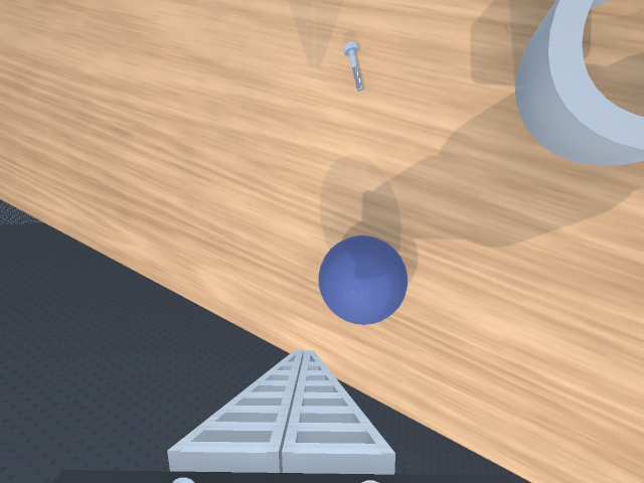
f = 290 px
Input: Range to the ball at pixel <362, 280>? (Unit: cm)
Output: 16.2 centimeters.
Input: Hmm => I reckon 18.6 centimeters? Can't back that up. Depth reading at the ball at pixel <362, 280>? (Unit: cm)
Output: 16.2 centimeters.
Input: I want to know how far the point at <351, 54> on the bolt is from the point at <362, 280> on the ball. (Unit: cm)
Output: 15 centimeters.
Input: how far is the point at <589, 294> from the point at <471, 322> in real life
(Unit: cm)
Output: 6.8 centimeters.
